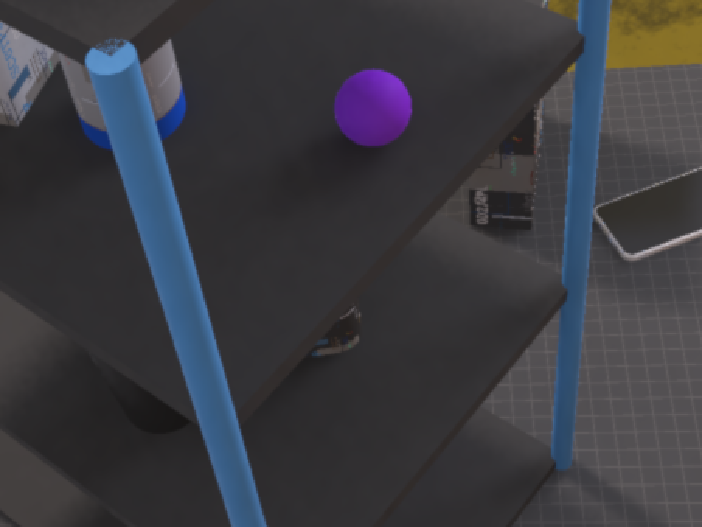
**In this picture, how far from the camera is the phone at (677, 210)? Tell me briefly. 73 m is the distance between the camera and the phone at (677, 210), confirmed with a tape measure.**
That 73 m doesn't fit this picture. I'd estimate 1.266 m.

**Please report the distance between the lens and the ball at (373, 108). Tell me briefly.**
0.68 m.

